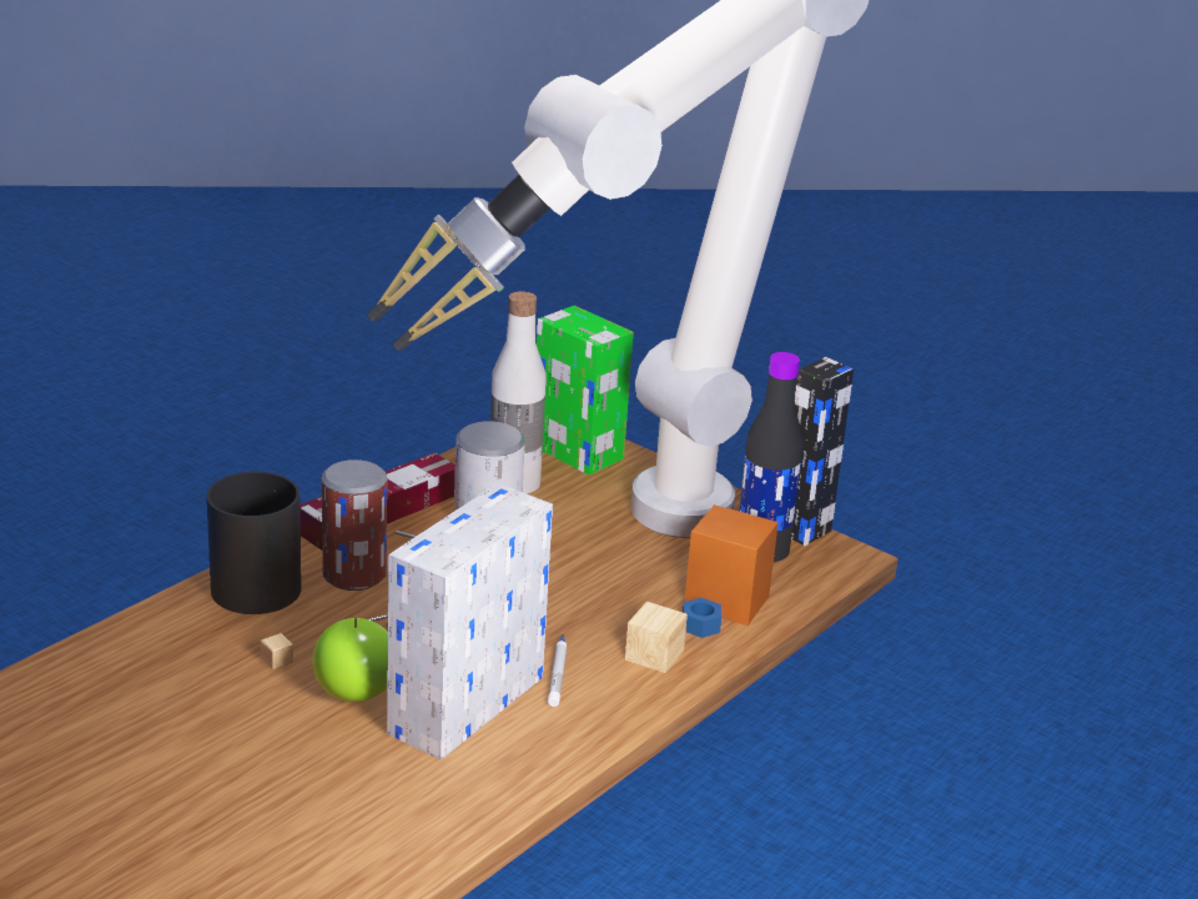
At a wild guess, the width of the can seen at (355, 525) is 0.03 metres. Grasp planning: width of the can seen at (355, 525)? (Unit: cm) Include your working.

Depth ≈ 193.2 cm
Edge pixels: (322, 525), (386, 525)
Size in the image = 386 − 322 = 64 px
Focal length ≈ 1900 px
Actual size = depth × size in the image ÷ focal length = 193.2 × 64 ÷ 1900 = 6.5 cm
